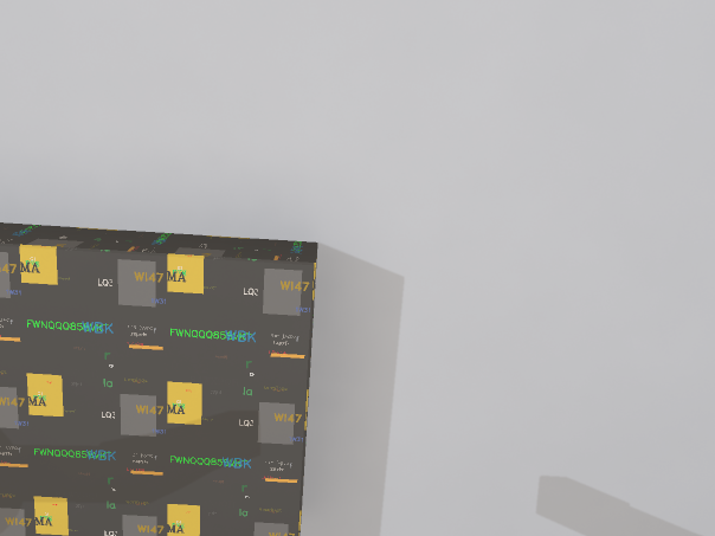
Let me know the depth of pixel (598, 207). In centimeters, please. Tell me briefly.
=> Roughly 28 cm.
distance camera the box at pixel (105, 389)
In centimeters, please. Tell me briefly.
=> Its depth is about 25 cm.
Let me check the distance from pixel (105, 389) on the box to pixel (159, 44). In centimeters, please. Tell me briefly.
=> It's about 13 cm.
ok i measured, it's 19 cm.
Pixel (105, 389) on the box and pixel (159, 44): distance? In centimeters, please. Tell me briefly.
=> Straight line: 19 cm.
